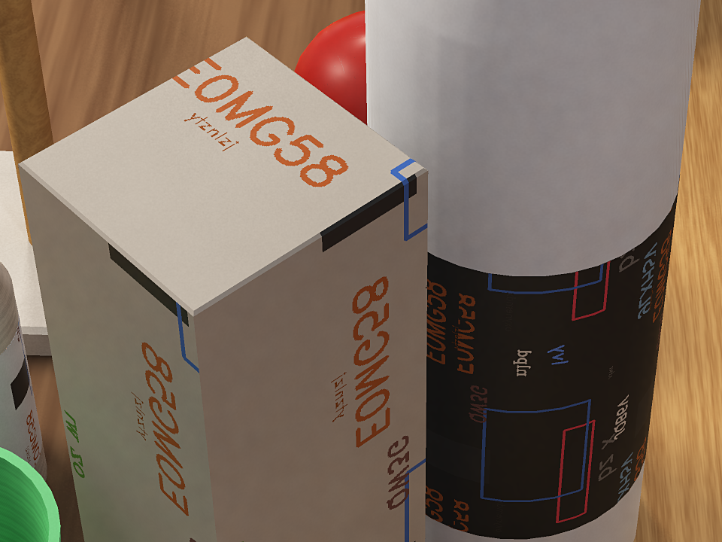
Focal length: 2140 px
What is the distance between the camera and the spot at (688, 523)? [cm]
about 71.4 cm
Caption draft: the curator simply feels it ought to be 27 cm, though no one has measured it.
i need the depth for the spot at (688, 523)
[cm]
about 71.4 cm
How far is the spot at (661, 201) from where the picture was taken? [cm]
about 58.3 cm
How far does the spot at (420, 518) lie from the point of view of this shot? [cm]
about 61.4 cm
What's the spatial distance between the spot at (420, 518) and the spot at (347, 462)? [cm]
about 5.4 cm
